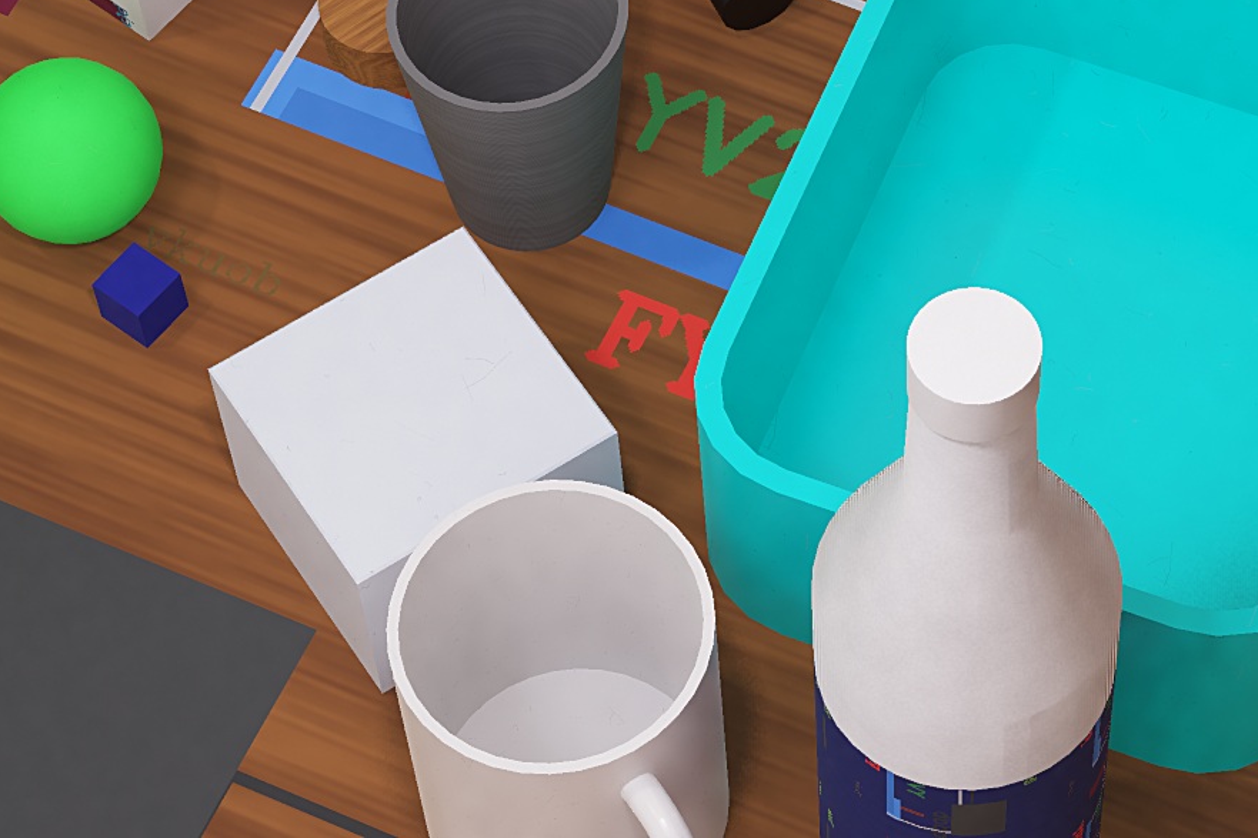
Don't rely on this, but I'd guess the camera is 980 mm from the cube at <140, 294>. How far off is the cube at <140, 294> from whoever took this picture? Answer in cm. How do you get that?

Physical size ≈ 2.6 cm
Endpoints: (111, 265), (170, 325)
Size in the image = √((170 − 111)² + (325 − 265)²) = 84 px
Focal length ≈ 4250 px
Distance = focal length × physical size ÷ size in the image = 4250 × 2.6 ÷ 84 = 131.5 cm
